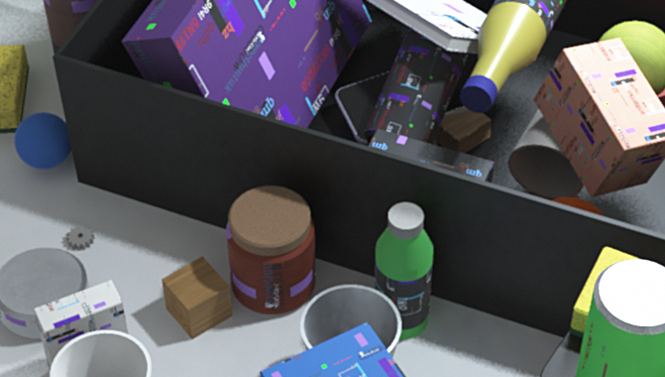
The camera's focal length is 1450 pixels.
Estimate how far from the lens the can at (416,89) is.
1405 mm

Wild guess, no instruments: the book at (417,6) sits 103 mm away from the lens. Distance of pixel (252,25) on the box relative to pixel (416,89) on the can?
170 mm

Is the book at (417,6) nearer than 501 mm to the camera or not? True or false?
False

